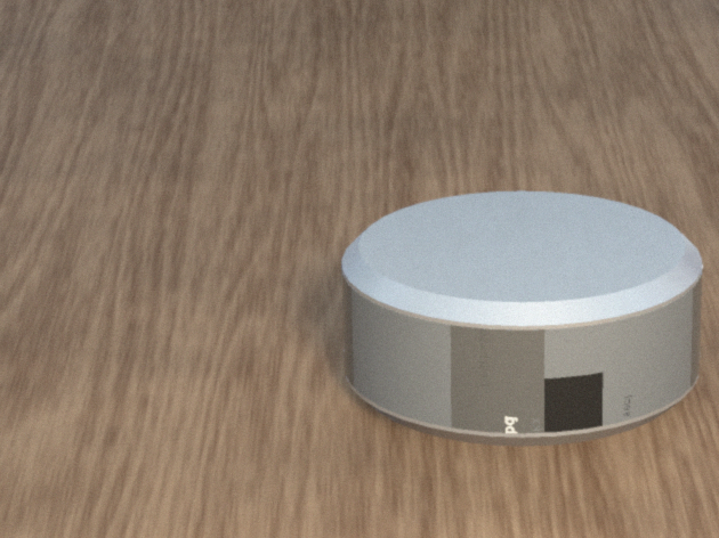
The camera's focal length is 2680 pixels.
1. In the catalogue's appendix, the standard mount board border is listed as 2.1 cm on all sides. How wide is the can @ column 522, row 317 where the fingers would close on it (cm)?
Roughly 8.3 cm
